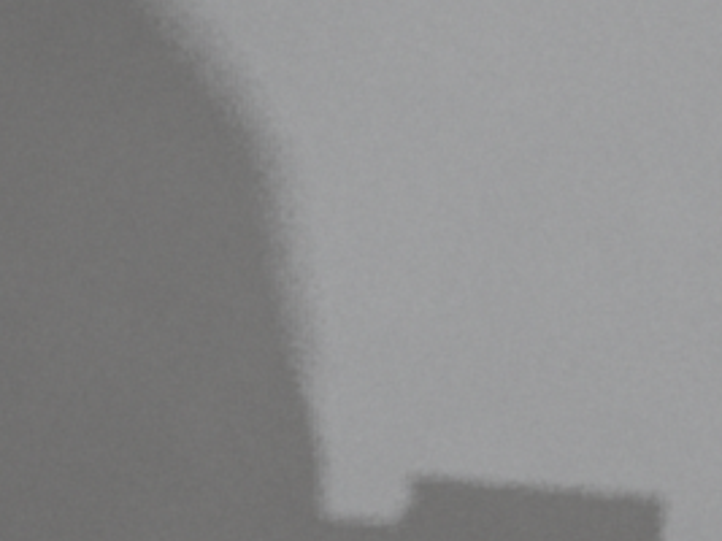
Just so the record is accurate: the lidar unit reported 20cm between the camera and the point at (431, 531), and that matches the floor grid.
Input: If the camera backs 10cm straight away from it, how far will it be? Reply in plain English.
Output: Going by the figure you gave, it's 30cm.
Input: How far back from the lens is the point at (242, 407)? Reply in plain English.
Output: The depth is 19.5cm.
